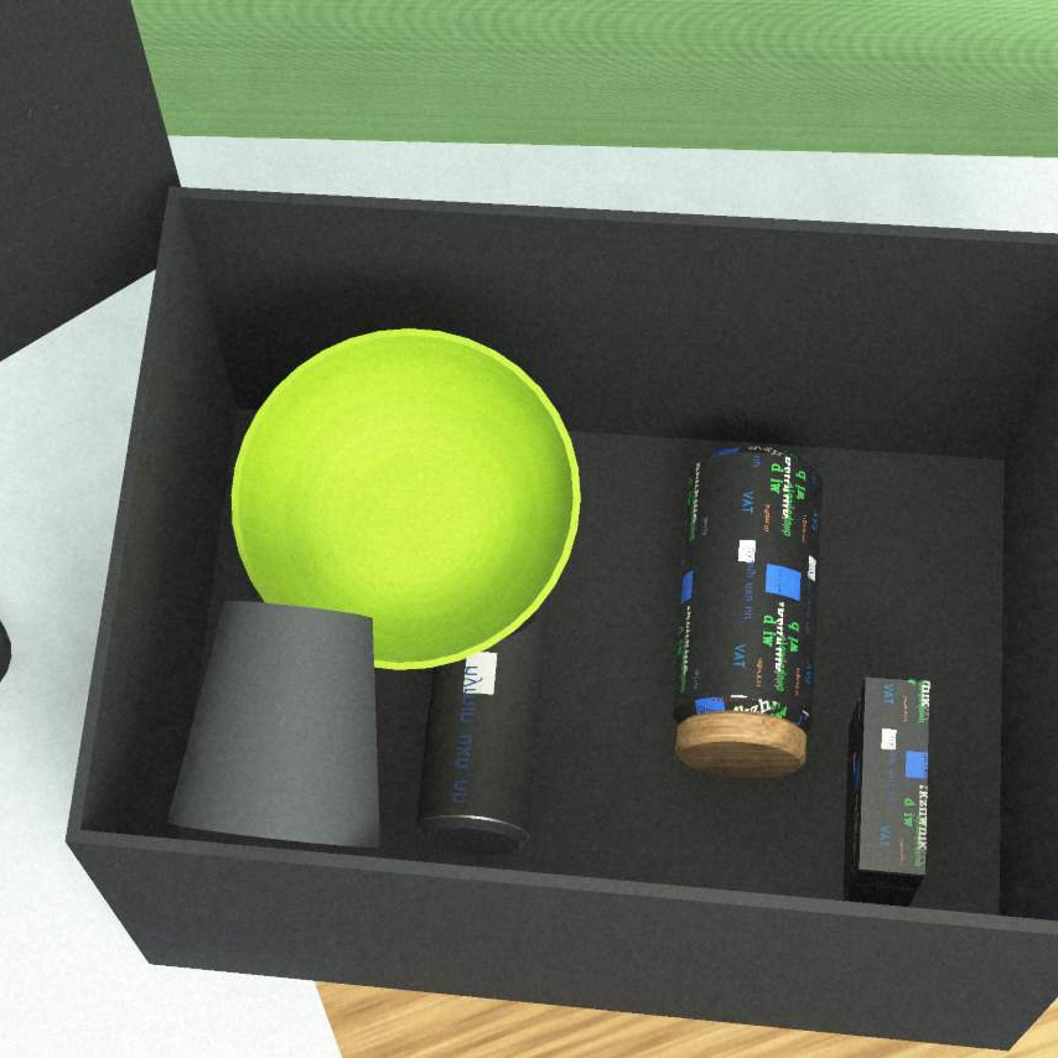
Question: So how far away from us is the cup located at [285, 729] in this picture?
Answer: 0.957 meters

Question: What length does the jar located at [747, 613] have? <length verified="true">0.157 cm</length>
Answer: About 0.157 meters, going by the photo. Is 0.157 cm a typo?

